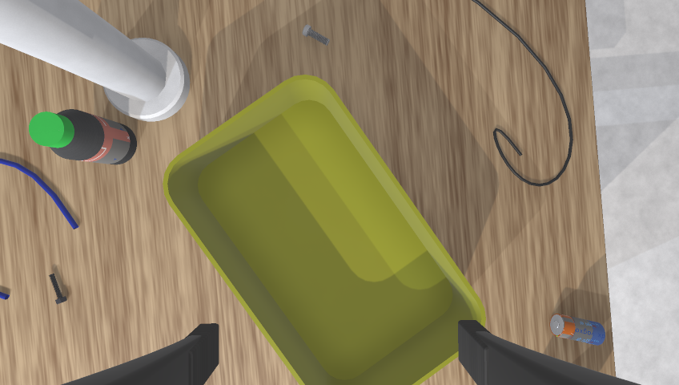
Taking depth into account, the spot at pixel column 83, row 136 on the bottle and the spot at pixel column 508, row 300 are 488 mm apart.
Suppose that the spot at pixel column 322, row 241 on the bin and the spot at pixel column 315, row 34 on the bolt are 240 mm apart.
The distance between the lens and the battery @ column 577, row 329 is 417 mm.
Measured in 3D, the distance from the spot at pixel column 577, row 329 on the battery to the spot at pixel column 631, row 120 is 1239 mm.
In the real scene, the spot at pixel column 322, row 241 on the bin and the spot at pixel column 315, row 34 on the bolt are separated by 240 mm, point to point.
